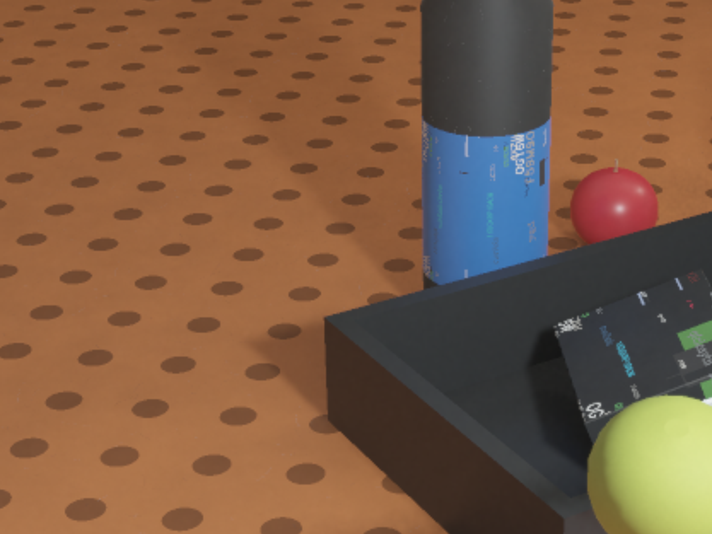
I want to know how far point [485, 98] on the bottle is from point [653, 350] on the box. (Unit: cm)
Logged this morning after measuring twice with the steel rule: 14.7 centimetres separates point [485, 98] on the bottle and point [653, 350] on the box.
14.7 centimetres
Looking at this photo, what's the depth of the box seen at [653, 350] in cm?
75 centimetres
